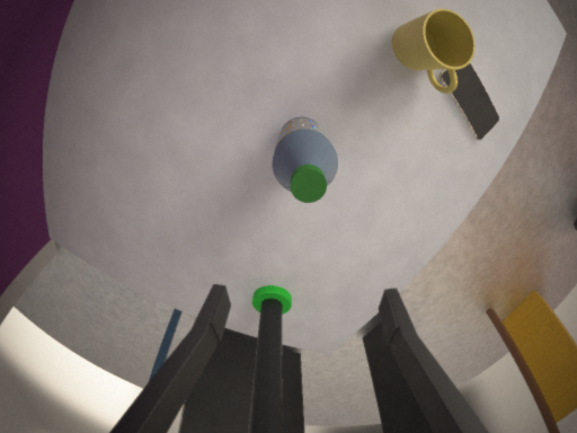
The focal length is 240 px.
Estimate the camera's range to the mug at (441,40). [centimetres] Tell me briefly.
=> Roughly 24.7 cm from the viewpoint.
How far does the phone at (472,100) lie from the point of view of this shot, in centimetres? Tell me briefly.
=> Maybe 30.2 cm.
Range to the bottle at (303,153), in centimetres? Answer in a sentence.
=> I'd say 21.5 cm.
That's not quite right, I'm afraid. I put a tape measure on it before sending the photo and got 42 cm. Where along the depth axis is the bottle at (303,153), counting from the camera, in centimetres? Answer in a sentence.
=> The stated value is 42 cm.
